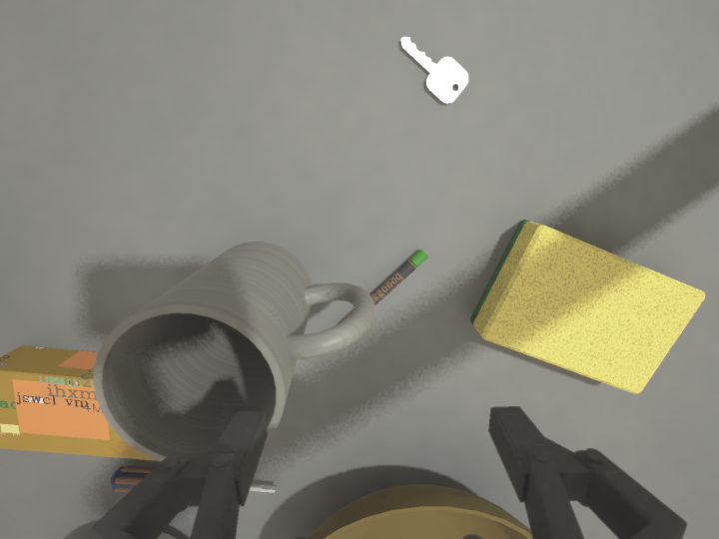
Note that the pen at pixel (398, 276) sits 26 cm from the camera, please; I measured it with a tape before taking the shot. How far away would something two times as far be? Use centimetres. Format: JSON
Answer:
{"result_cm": 52}
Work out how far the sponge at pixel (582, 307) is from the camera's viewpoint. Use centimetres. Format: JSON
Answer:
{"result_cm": 24.7}
